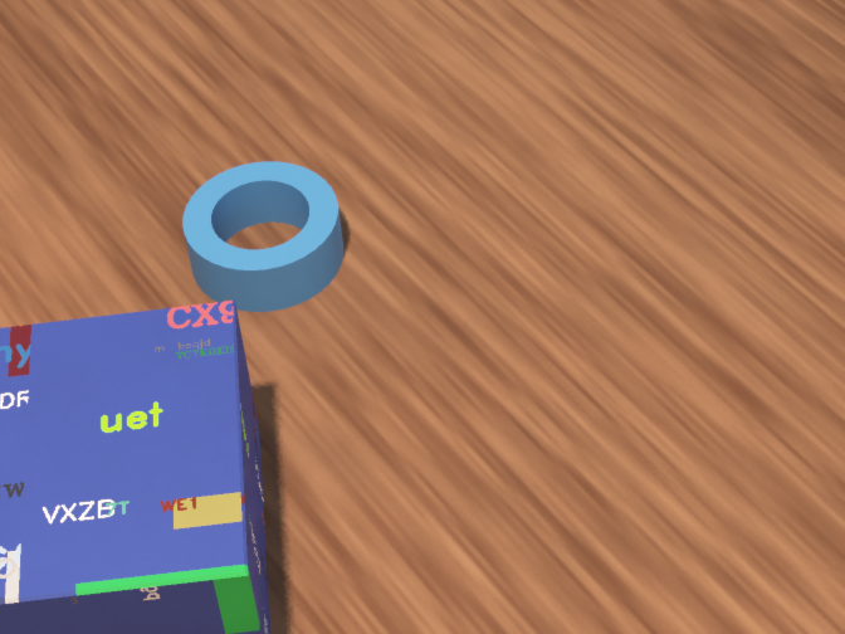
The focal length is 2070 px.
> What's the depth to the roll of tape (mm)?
The range from the camera to the roll of tape is 648 mm.
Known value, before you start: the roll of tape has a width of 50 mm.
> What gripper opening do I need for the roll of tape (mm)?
The true width of the roll of tape is 50 mm.
